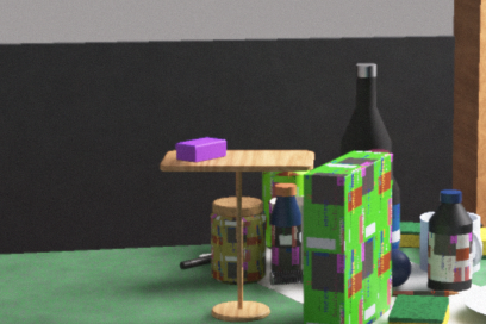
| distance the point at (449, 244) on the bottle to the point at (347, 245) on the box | 0.29 m |
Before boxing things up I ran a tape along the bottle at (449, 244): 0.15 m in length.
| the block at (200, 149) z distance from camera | 2.02 m |
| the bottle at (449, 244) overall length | 0.15 m |
